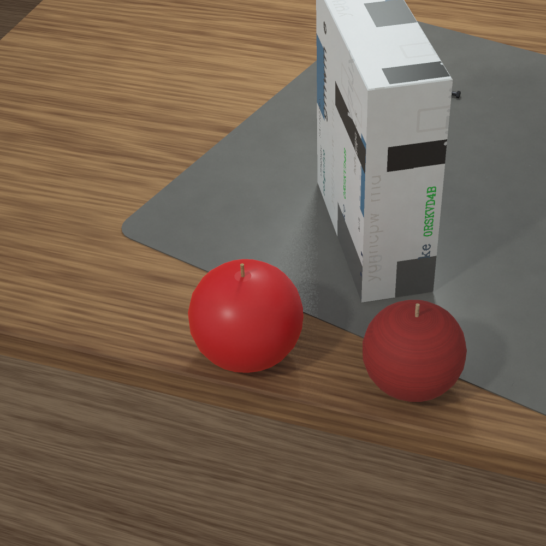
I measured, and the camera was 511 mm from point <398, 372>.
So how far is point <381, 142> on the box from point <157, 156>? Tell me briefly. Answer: Straight line: 236 mm.
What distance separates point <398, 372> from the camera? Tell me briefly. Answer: It's 511 mm away.
